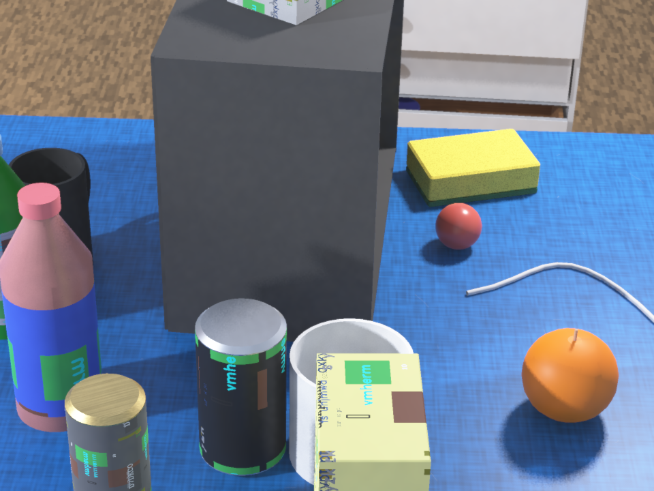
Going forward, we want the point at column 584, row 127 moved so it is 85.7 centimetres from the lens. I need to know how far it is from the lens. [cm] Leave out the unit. 351.8
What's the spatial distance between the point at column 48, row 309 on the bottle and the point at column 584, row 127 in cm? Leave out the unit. 259.6
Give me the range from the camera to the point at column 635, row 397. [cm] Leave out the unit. 119
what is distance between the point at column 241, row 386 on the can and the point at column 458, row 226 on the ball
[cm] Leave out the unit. 35.7
